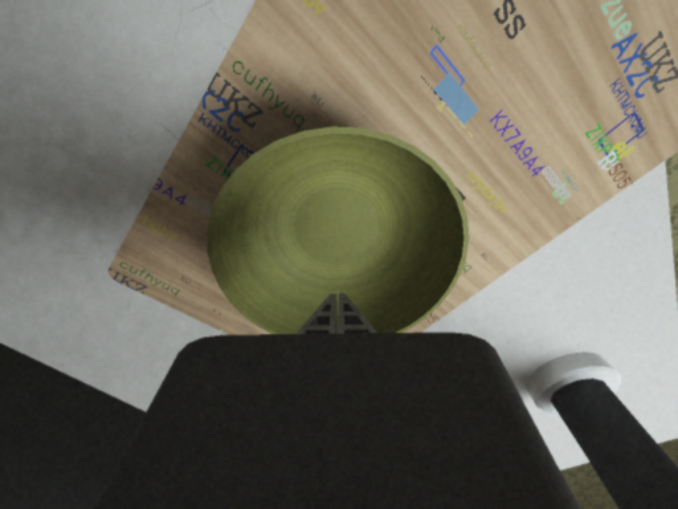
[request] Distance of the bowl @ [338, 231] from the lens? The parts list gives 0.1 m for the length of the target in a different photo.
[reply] Roughly 0.221 m
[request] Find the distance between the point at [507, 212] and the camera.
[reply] Roughly 0.221 m
